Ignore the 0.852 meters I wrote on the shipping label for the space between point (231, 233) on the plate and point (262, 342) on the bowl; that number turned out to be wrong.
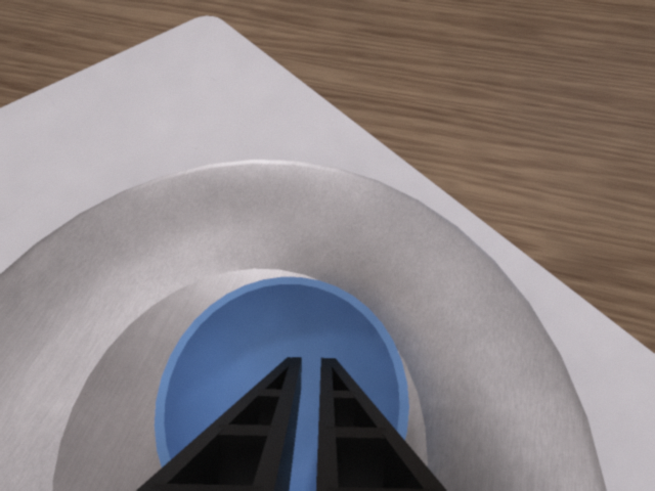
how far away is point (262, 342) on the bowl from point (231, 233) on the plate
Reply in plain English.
Measured in 3D, the distance from point (231, 233) on the plate to point (262, 342) on the bowl is 0.054 meters.

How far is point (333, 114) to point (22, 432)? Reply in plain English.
Point (333, 114) and point (22, 432) are 0.207 meters apart.

